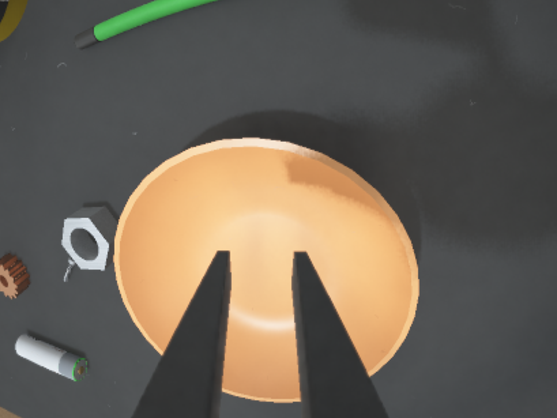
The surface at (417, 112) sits 14.1 cm from the camera.
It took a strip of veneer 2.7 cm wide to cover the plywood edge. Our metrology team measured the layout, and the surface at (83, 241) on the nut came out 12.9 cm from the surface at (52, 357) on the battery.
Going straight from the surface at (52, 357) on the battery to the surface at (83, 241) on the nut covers 12.9 cm.
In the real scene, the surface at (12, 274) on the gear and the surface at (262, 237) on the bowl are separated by 19.3 cm, point to point.
